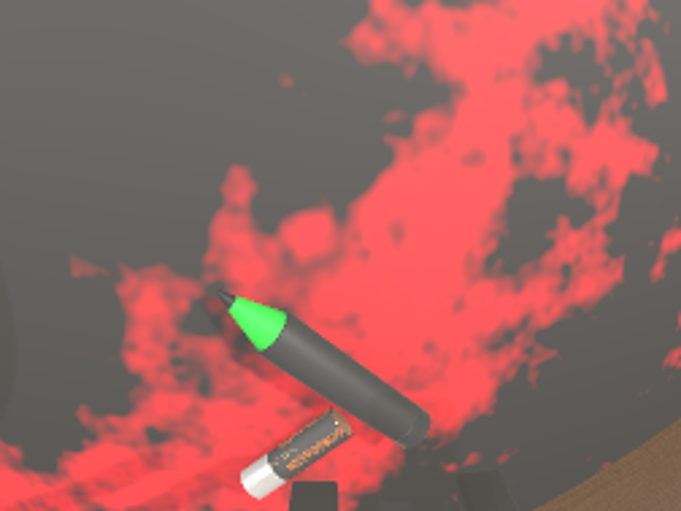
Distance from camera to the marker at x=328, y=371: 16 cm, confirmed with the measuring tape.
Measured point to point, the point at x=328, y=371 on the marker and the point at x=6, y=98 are 13.9 cm apart.
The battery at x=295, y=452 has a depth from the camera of 17.8 cm.
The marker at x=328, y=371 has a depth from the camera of 16 cm.
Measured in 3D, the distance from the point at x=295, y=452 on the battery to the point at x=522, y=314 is 10.7 cm.
